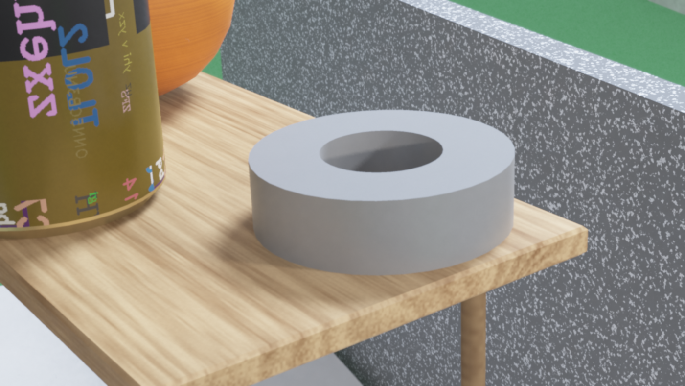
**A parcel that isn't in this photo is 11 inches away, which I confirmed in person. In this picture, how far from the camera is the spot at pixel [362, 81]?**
25 inches

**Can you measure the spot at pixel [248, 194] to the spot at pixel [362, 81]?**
12.8 inches

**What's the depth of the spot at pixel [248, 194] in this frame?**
12.6 inches

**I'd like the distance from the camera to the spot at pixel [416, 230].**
10.4 inches

